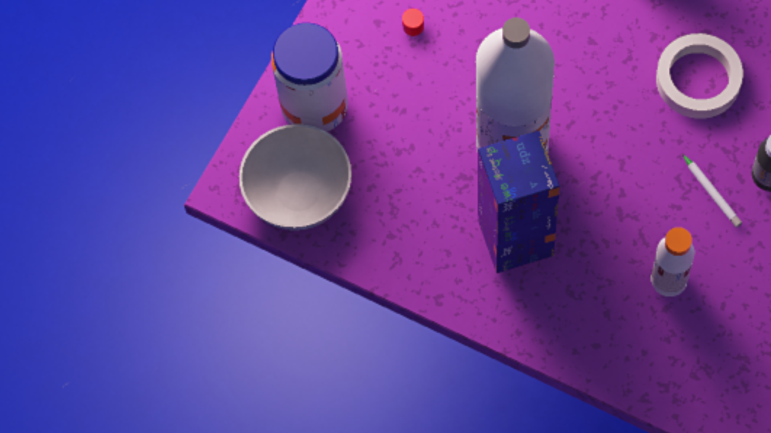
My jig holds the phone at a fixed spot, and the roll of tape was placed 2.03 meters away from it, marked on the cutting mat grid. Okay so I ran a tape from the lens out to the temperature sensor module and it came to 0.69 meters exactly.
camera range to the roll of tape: 2.03 meters
